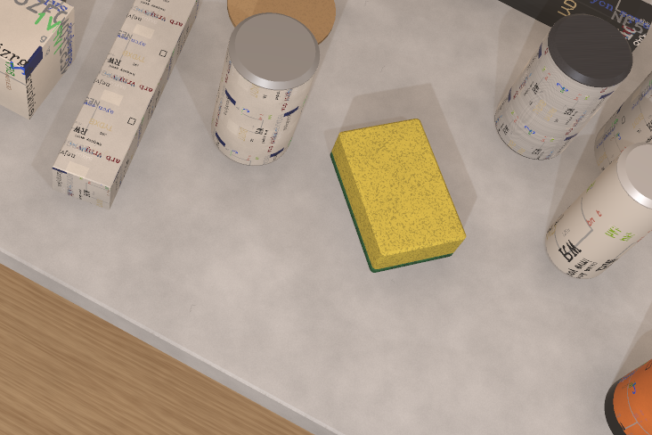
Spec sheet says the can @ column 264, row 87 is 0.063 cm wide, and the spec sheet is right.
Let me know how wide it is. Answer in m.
About 0.063 metres, going by the photo. Is 0.063 cm a typo?
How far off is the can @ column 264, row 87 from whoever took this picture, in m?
0.712 metres.
